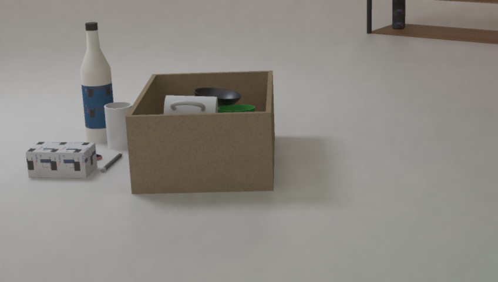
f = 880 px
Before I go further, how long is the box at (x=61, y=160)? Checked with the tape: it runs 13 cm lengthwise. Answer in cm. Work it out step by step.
Actual size ≈ 13.0 cm (your figure)
There's nothing to calculate: the length is 13.0 cm.
